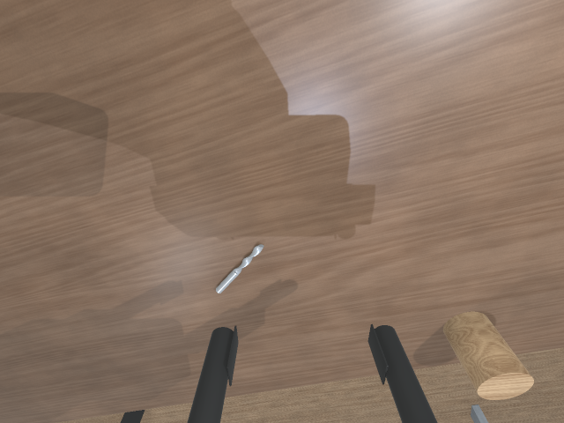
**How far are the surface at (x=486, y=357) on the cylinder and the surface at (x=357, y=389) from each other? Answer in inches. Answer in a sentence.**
I get 64.6 inches.

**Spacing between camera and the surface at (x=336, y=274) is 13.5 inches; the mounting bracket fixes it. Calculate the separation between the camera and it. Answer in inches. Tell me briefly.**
Based on your figure, 13.5 inches.

